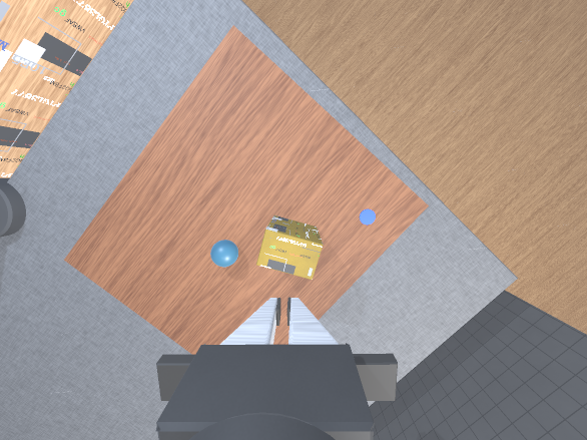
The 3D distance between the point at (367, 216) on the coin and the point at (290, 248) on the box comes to 0.149 meters.
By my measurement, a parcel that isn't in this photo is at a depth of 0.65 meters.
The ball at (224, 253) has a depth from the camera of 0.329 meters.
